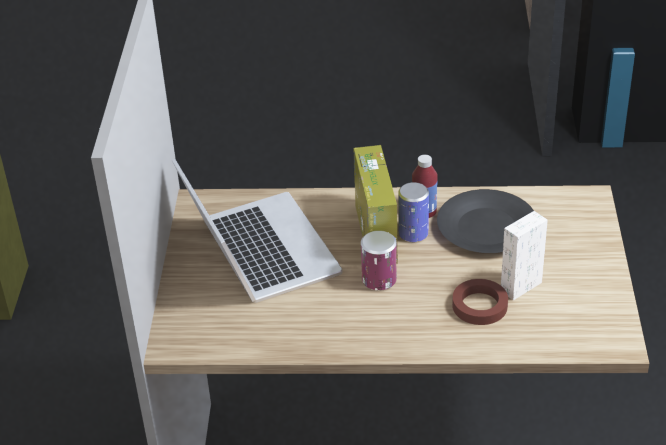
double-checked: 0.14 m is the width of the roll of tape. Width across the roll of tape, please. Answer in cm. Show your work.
Physical size = 14.0 cm (as stated)
Answer: 14.0 cm
